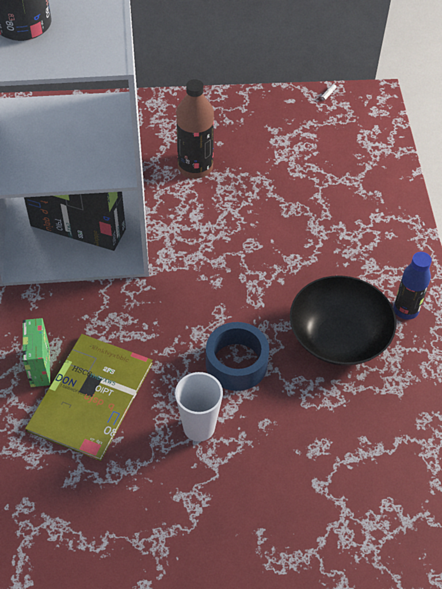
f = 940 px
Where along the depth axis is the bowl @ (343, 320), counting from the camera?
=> around 1.57 metres
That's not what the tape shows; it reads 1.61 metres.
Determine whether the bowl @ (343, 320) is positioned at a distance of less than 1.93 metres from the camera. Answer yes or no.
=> yes
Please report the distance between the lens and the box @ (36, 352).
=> around 1.47 metres
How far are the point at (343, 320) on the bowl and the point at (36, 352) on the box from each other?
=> around 0.52 metres
